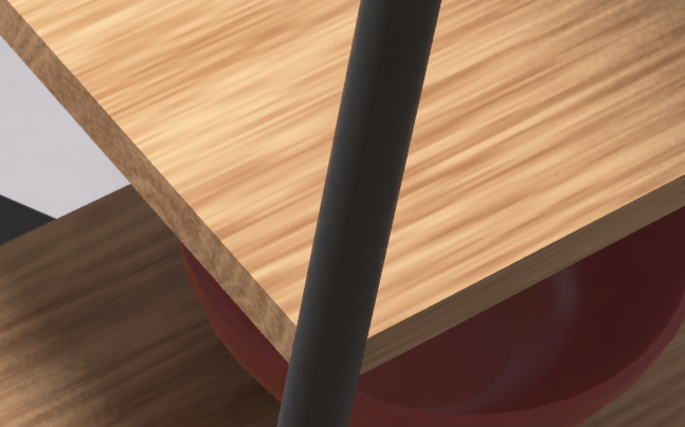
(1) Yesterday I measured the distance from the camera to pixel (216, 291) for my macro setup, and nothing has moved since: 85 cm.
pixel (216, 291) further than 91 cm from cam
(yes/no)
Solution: no
